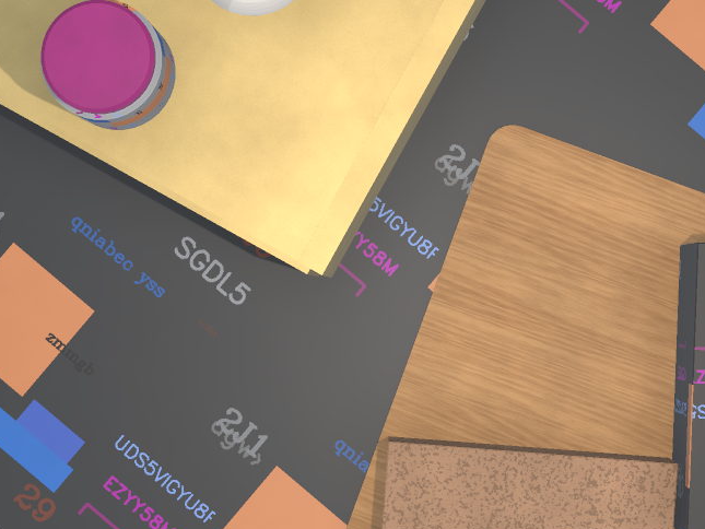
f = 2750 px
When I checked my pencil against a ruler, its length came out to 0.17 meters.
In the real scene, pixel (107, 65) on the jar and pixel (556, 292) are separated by 0.43 meters, point to point.
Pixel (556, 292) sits 1.73 meters from the camera.
